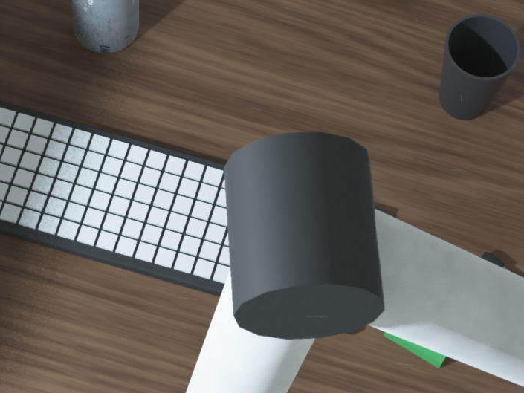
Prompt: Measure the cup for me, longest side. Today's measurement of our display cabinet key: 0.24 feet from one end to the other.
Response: 0.4 feet

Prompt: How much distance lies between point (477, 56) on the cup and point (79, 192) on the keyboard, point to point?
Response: 1.4 feet

